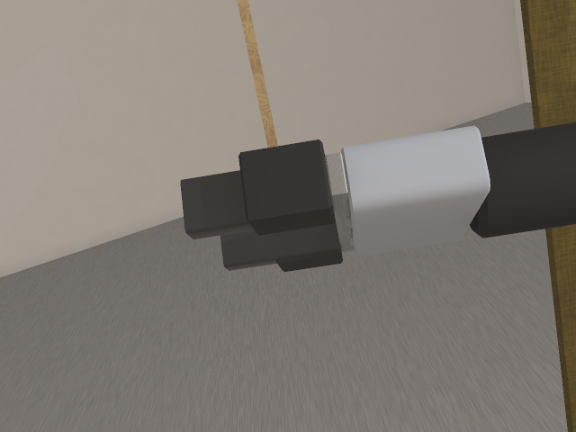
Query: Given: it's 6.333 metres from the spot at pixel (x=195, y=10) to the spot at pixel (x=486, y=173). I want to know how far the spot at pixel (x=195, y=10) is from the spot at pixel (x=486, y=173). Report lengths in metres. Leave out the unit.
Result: 6.333
